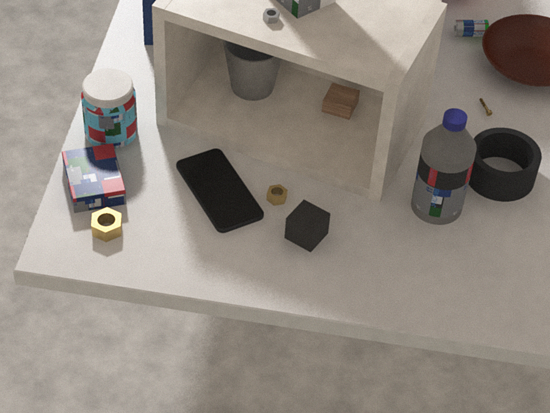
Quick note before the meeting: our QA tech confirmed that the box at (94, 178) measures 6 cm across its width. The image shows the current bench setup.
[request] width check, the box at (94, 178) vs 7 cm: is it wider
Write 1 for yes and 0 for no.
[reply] 0
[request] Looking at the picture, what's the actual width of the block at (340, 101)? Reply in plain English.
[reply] For the block at (340, 101), the width is 4 cm.
